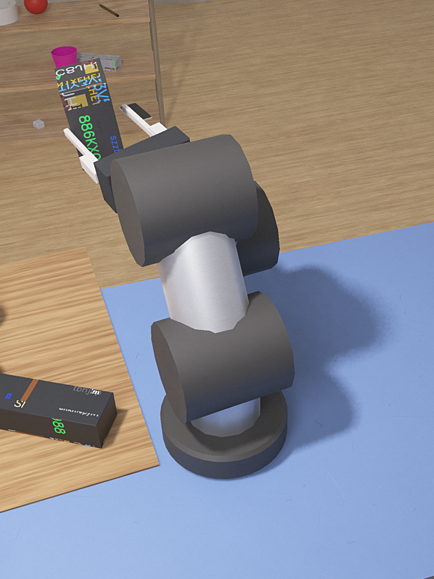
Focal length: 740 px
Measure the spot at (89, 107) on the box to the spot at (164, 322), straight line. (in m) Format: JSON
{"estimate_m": 0.398}
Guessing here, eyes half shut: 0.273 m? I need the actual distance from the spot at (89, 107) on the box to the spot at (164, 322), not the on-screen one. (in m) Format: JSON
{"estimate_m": 0.398}
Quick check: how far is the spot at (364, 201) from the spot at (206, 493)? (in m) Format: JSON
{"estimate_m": 1.634}
